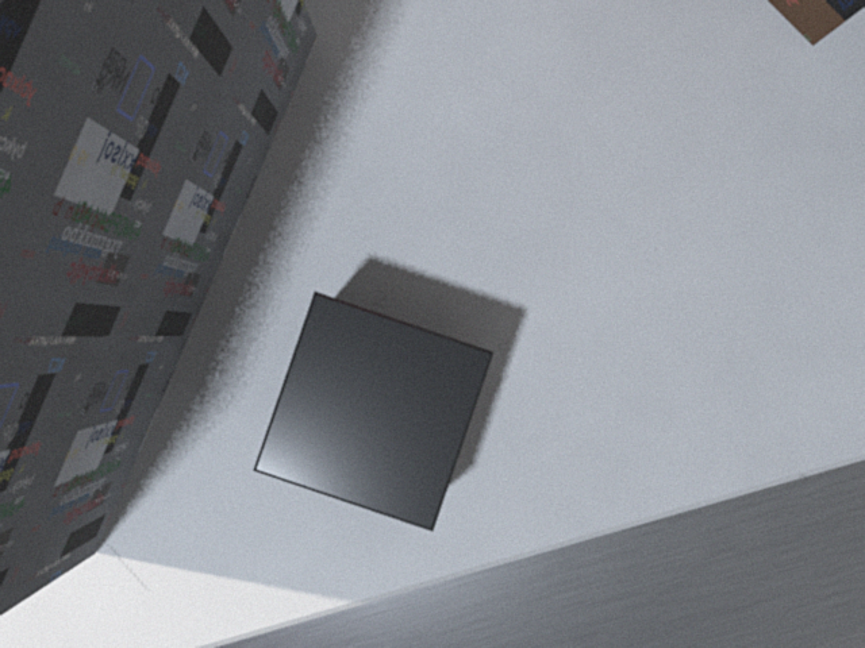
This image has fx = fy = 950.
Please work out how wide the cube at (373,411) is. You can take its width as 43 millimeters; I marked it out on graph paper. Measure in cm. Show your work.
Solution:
Real span = 4.3 cm (given)
Answer: 4.3 cm
